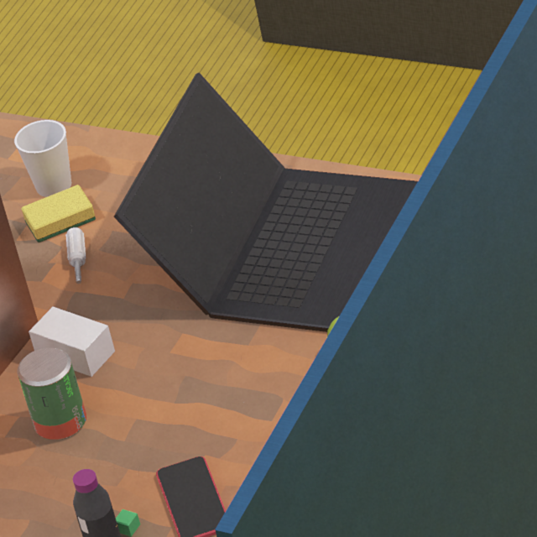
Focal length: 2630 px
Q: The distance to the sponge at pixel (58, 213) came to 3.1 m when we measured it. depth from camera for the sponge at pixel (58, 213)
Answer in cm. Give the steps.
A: Distance from the camera ≈ 310.0 cm (given)
There's nothing to calculate: the depth is 310.0 cm.
